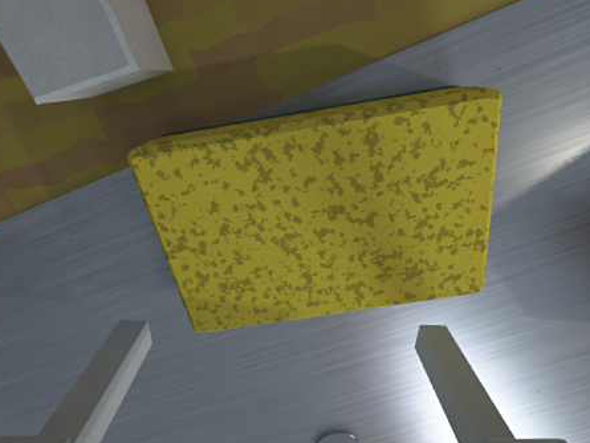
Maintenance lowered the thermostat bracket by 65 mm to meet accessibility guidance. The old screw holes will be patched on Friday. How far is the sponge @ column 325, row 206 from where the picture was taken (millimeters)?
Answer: 94 mm
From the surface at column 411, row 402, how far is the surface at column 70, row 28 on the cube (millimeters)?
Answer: 200 mm
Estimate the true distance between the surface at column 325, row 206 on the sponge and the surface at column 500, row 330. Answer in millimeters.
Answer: 116 mm
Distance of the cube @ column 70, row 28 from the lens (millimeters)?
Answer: 74 mm
